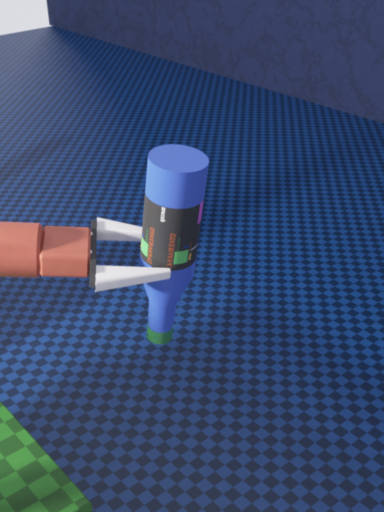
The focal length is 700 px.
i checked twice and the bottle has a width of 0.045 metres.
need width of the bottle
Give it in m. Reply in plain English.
The stated value is 0.045 metres.
